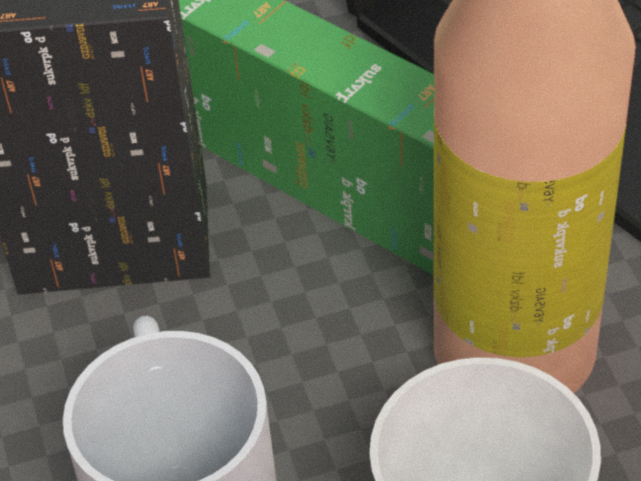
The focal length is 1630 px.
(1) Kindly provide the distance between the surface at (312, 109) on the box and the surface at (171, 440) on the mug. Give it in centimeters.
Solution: about 17.6 centimeters
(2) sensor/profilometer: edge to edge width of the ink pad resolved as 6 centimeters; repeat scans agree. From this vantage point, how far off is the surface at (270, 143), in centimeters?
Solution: about 80.4 centimeters
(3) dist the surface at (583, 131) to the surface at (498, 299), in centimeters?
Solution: about 10 centimeters
